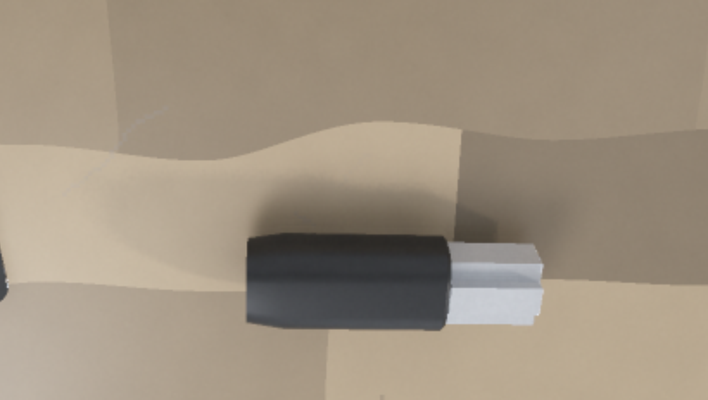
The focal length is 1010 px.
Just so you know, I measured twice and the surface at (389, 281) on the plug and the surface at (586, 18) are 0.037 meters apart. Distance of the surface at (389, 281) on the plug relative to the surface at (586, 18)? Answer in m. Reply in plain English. A string stretched from the surface at (389, 281) on the plug to the surface at (586, 18) would measure 0.037 meters.
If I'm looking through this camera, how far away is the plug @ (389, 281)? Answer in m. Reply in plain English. The plug @ (389, 281) has a depth from the camera of 0.117 meters.
